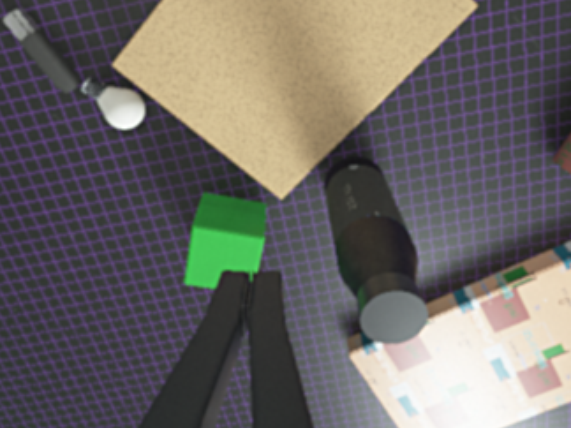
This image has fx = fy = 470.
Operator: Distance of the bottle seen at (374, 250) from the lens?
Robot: approx. 235 millimetres
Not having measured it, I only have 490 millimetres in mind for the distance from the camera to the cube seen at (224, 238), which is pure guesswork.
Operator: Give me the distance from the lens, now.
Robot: approx. 302 millimetres
